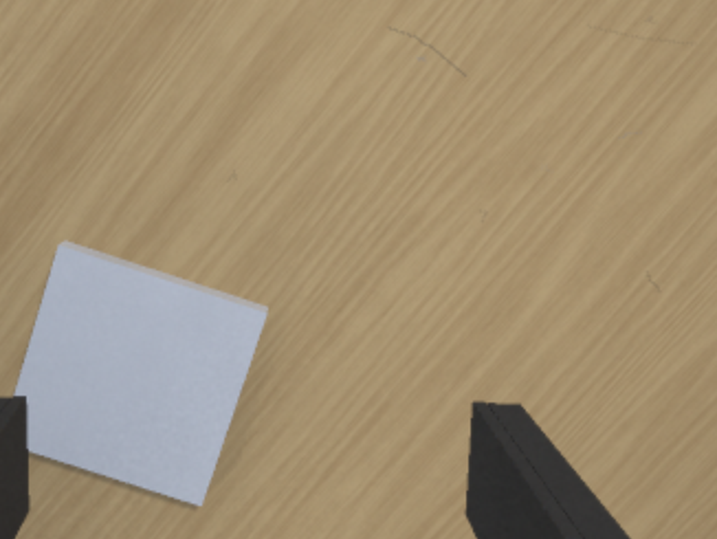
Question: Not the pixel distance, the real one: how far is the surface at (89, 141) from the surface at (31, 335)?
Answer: 2.5in

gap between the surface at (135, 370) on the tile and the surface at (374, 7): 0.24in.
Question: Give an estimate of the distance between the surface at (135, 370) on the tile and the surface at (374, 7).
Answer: That 0.24in doesn't fit this picture. I'd estimate 5.3in.

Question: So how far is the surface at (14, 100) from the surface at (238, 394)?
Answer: 4.5in

